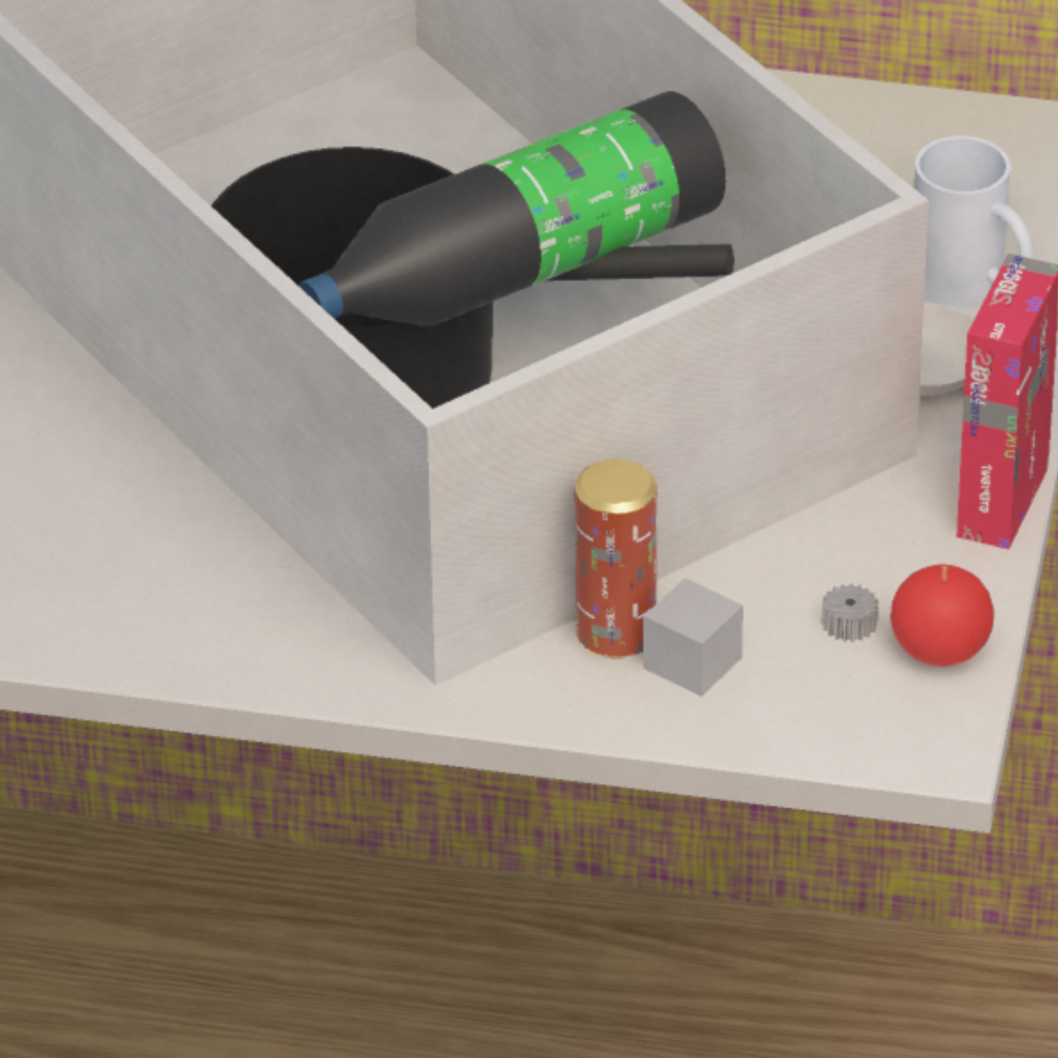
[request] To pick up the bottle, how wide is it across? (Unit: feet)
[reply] Roughly 0.3 ft
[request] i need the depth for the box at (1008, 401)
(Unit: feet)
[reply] Roughly 12.4 ft
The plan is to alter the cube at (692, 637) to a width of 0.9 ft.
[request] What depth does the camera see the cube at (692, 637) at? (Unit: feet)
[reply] Roughly 12.2 ft
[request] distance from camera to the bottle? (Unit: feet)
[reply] Roughly 12.5 ft
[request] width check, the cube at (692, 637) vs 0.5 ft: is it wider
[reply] No
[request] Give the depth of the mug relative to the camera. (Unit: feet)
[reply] Roughly 13.1 ft
